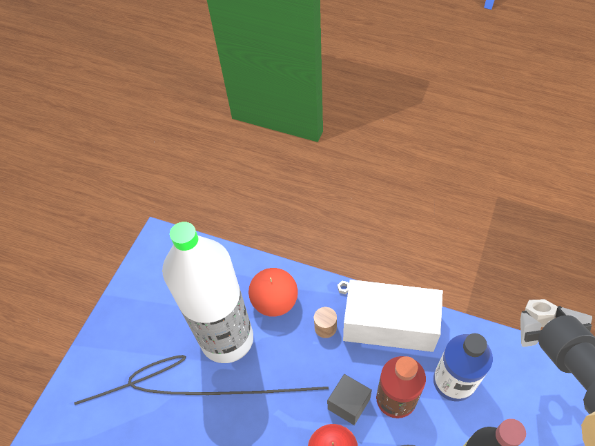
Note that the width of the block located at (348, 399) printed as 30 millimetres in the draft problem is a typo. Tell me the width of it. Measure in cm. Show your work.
Depth ≈ 84.6 cm
Endpoints: (334, 390), (364, 408)
Size in pixels = sqrt((364 - 334)^2 + (408 - 390)^2) = 35 px
Focal length ≈ 570 px
Real size = depth * size in pixels / focal length = 84.6 * 35 / 570 = 5.2 cm
